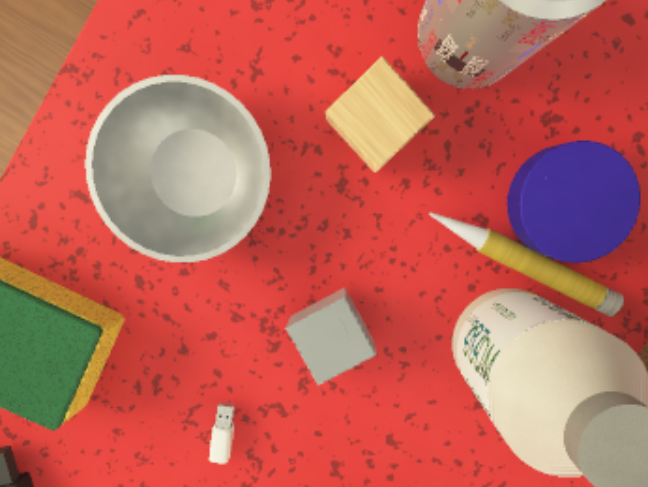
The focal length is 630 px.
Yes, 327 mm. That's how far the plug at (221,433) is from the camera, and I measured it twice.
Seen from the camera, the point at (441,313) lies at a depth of 332 mm.
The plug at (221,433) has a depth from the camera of 327 mm.
